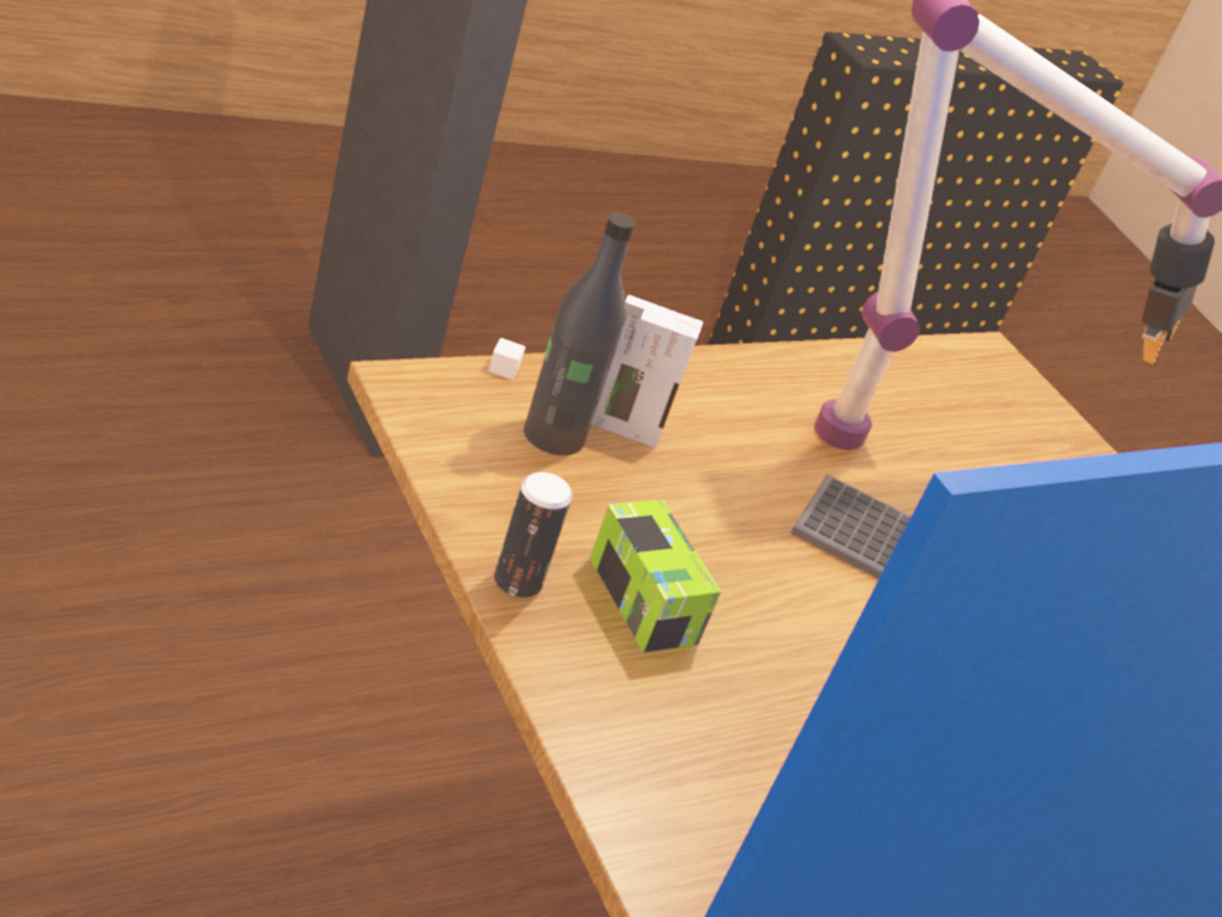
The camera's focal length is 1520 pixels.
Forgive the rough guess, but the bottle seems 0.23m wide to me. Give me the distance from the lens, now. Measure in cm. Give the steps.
Physical size ≈ 7.3 cm
Endpoints: (555, 323), (617, 344)
Apparent size = √((617 - 555)² + (344 - 323)²) = 65 px
Depth = focal length · physical size / apparent size = 1520 · 7.3 / 65 = 170.7 cm
